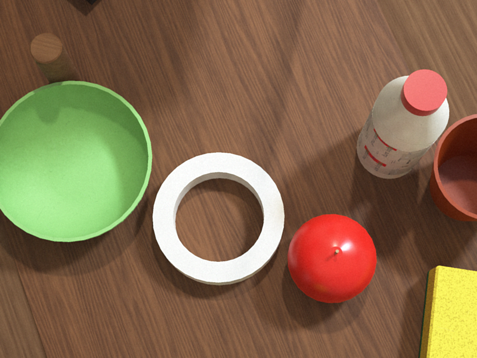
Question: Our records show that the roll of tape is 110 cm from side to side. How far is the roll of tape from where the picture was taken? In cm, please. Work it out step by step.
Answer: 110 cm can't be right, so I'll go by the picture.
Real size ≈ 10.9 cm
Opposite edges: (172, 264), (265, 172)
Size in the image = √((265 - 172)² + (264 - 172)²) = 131 px
Focal length ≈ 850 px
Depth = focal length × real size / size in the image = 850 × 10.9 / 131 = 70.7 cm
